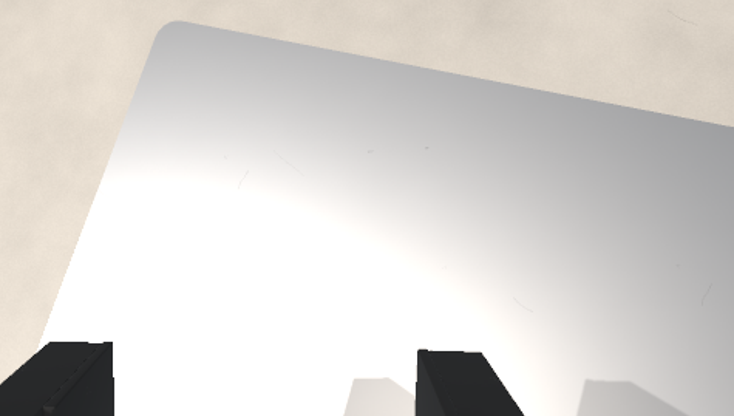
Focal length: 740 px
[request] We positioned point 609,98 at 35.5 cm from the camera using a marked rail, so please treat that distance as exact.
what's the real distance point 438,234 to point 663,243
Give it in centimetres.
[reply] 9.5 cm
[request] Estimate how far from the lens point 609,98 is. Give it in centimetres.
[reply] 35.5 cm
